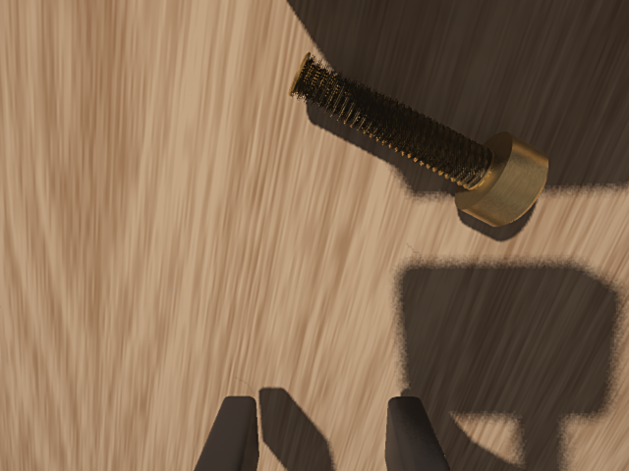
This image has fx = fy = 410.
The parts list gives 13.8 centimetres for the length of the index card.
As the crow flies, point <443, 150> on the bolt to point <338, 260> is 4 centimetres.
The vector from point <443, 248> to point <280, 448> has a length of 8.3 centimetres.
